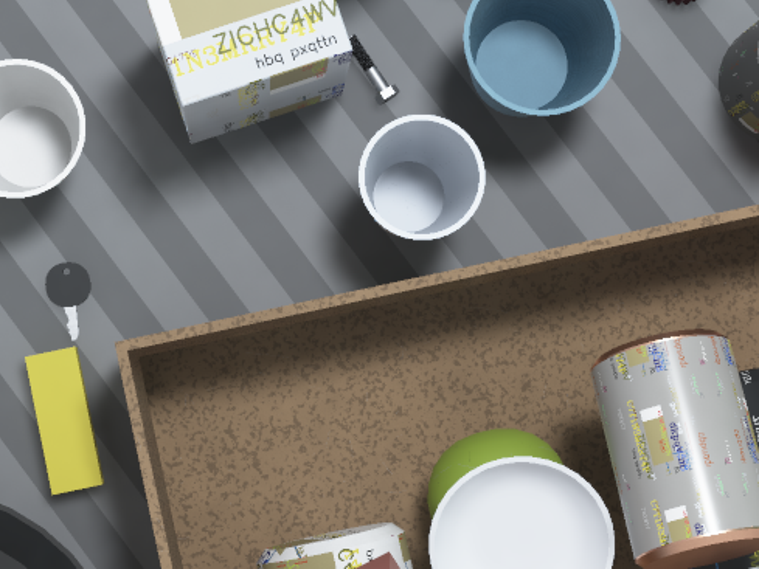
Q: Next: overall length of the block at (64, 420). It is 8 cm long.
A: 8 cm.
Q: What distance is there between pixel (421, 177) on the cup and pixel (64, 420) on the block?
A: 25 cm.
